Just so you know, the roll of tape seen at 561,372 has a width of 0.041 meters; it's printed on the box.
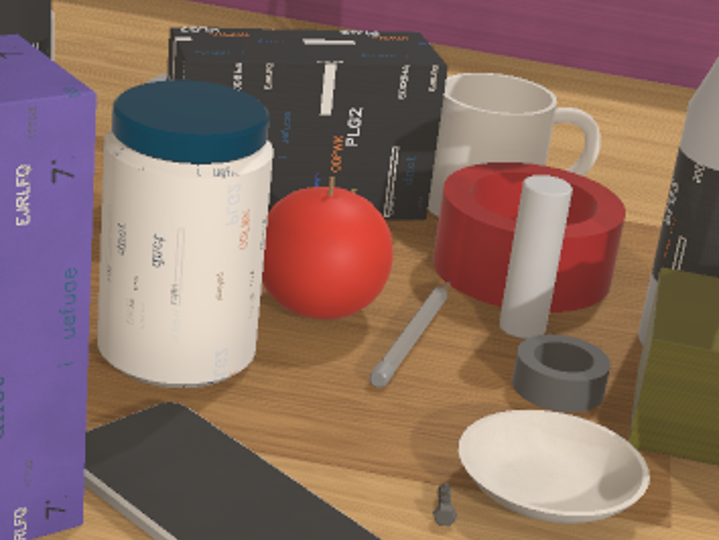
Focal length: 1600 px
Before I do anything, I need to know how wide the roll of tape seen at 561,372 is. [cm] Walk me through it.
Actual span = 4.1 cm, as given
There's nothing to calculate: the width is 4.1 cm.
